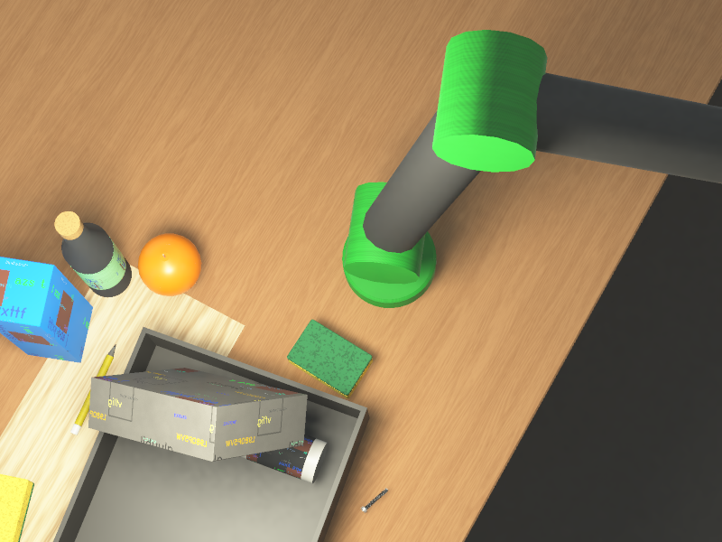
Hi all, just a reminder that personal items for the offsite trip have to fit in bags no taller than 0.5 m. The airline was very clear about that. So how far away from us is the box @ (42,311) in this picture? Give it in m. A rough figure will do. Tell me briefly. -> About 1.7 m.
